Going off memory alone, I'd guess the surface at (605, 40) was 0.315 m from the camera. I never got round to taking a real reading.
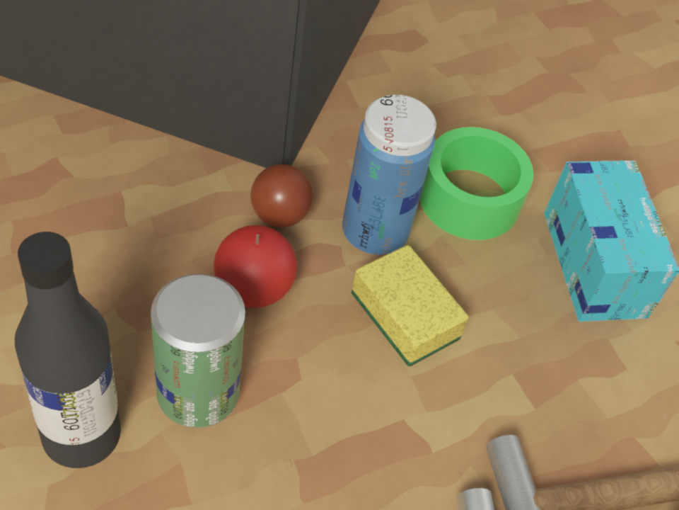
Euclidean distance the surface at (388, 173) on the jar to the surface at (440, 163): 0.15 m
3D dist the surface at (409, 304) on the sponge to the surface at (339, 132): 0.236 m
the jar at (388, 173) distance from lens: 0.802 m
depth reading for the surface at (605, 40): 1.118 m
